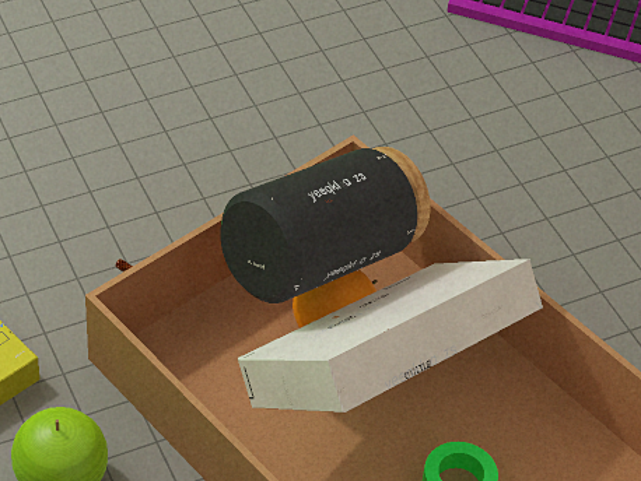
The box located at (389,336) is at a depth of 45.9 inches.
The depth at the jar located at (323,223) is 47.6 inches.
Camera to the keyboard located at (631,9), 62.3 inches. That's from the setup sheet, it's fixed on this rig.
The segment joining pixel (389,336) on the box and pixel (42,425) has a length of 9.6 inches.
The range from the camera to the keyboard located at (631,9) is 62.3 inches.
